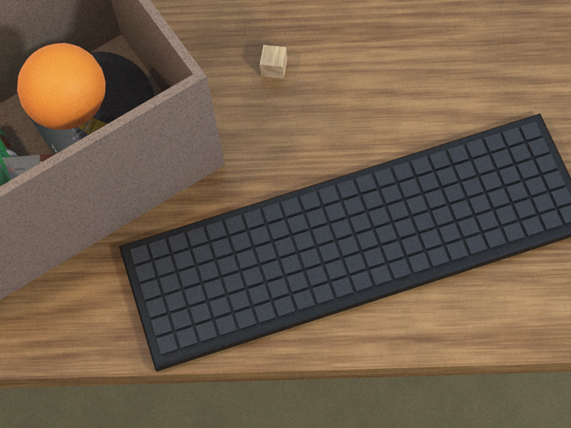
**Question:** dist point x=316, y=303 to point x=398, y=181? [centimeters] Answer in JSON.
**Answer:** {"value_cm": 14.9}

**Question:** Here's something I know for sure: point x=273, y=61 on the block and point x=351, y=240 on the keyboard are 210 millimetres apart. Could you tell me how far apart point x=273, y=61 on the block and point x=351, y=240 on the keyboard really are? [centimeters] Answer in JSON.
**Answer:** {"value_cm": 21}

